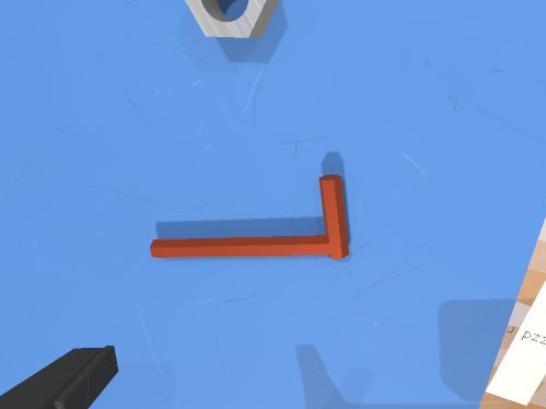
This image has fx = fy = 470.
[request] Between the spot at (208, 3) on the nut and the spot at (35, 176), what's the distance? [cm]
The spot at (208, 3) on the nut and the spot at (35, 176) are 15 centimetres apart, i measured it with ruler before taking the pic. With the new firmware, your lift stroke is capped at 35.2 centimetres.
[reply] 15 centimetres.
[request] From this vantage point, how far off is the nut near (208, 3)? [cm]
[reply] Approximately 21.9 centimetres.
